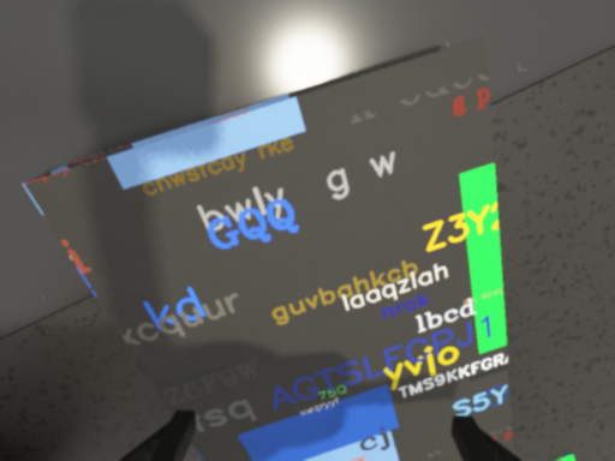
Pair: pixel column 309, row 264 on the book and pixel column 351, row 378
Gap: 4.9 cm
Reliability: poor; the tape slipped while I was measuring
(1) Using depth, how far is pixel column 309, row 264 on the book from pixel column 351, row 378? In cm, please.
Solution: 5.5
